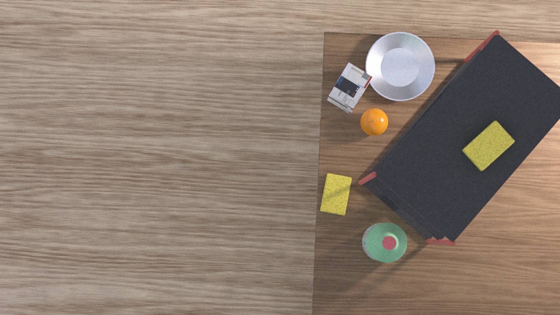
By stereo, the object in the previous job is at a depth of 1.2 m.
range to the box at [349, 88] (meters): 3.73
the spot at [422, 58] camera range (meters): 3.89
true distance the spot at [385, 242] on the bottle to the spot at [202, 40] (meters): 1.19
